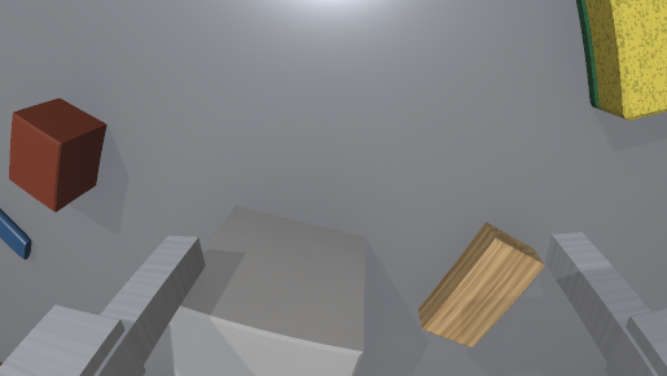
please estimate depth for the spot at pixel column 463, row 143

~134 mm

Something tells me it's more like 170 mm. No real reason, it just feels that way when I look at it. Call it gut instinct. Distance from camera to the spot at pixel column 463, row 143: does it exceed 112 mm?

Yes

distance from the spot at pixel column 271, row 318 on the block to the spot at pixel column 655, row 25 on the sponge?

~155 mm

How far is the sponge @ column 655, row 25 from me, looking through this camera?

~85 mm

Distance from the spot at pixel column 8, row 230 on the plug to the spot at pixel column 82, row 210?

~68 mm

